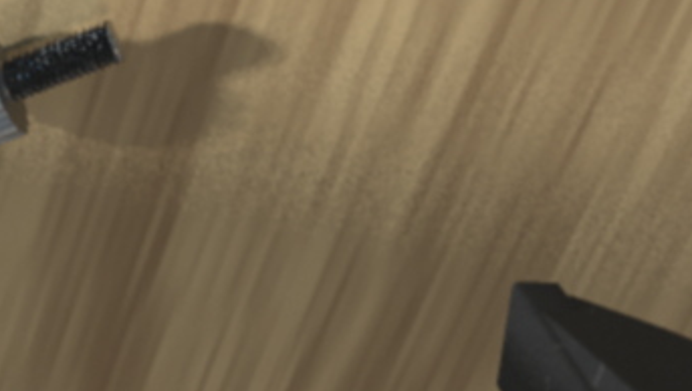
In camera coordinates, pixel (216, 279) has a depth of 213 millimetres.
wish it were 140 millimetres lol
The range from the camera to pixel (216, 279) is 213 millimetres.
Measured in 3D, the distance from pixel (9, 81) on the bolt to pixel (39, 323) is 54 millimetres.
